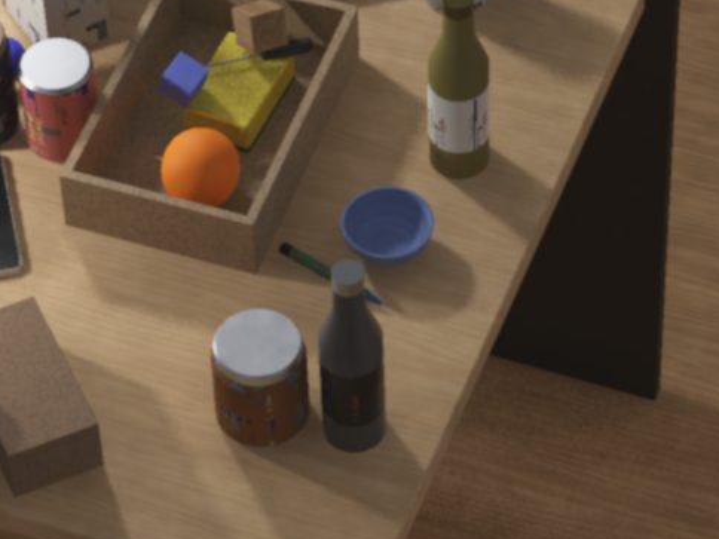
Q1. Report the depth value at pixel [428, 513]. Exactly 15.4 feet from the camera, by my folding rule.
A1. 15.4 feet

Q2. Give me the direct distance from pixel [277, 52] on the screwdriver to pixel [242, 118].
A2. ~0.3 feet

